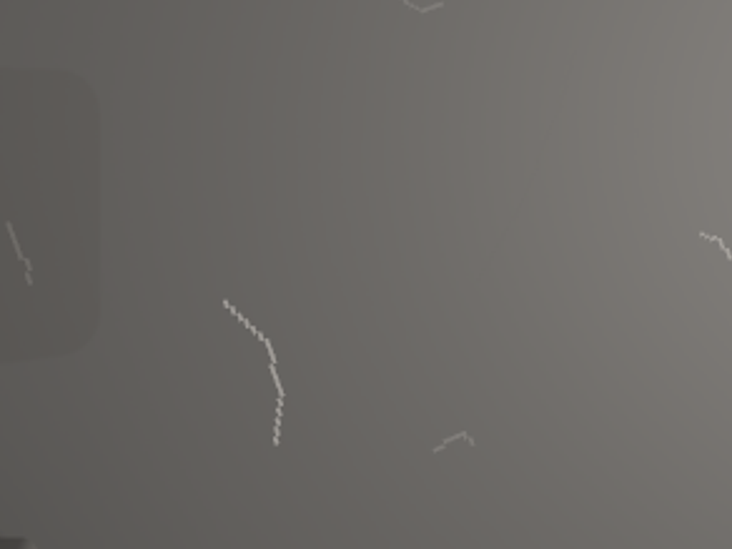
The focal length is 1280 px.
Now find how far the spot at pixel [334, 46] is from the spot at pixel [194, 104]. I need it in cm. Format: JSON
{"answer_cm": 1.9}

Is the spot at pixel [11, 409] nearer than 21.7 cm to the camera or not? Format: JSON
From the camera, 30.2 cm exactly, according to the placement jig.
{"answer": false}

